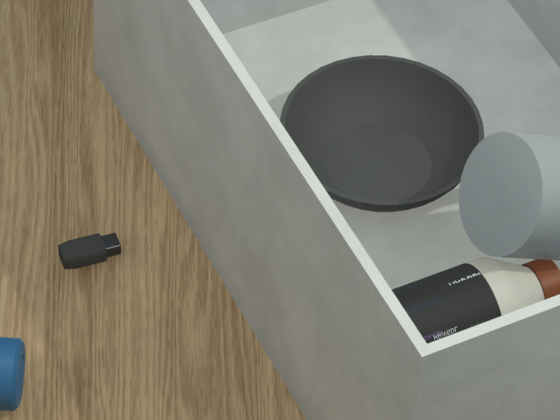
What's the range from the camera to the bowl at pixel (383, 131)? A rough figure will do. Approximately 1.4 m.
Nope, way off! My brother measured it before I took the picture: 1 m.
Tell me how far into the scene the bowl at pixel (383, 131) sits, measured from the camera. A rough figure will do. 1 m.
